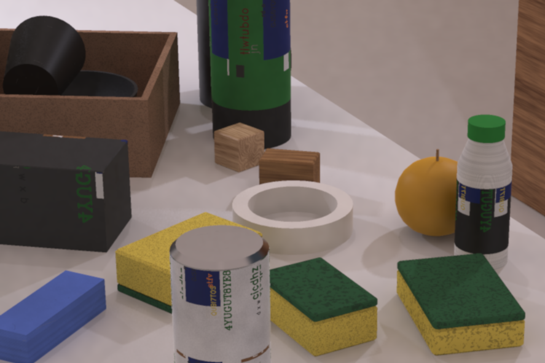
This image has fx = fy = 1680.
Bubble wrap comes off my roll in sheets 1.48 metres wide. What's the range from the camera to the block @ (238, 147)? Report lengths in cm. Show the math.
True size ≈ 4.5 cm
Edge pixels: (214, 147), (263, 147)
Size in pixels = 263 − 214 = 49 px
Distance from the camera = focal length × true size ÷ size in pixels = 1680 × 4.5 ÷ 49 = 154.3 cm
